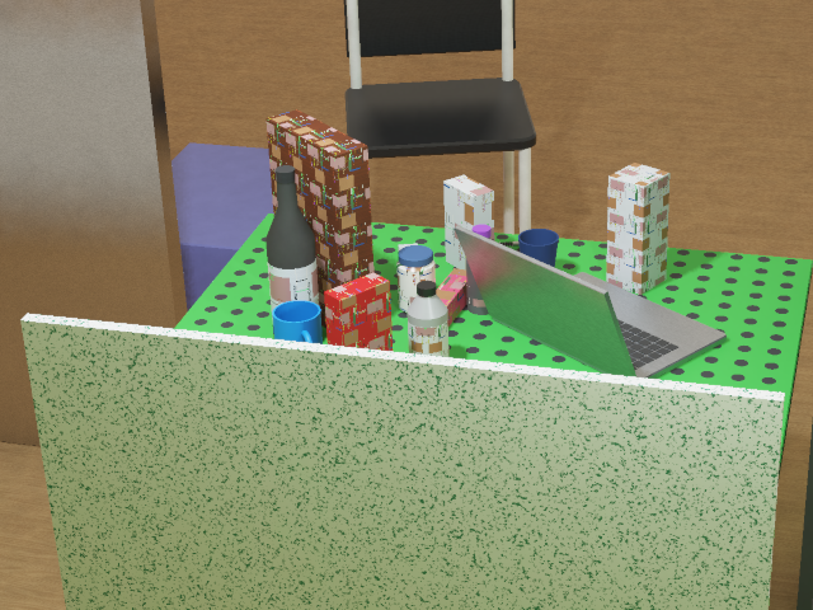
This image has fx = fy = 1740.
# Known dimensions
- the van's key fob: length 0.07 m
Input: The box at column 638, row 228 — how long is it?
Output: ~0.21 m.
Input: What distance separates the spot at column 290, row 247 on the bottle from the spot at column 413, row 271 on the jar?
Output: ~0.24 m.
